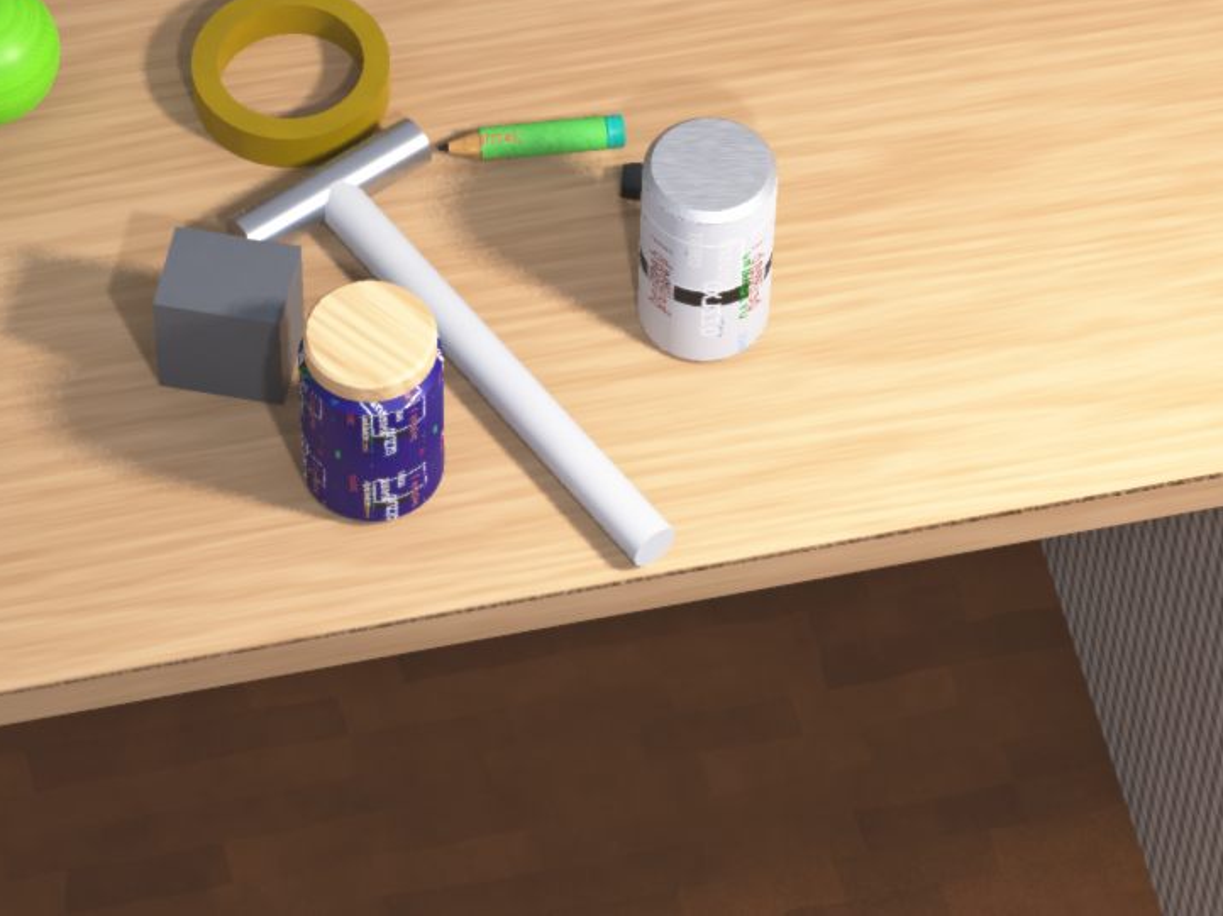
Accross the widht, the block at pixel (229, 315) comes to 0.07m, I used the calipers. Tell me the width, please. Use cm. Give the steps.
Real size: about 7.0 cm (from the question)
There's nothing to calculate: the width is 7.0 cm.
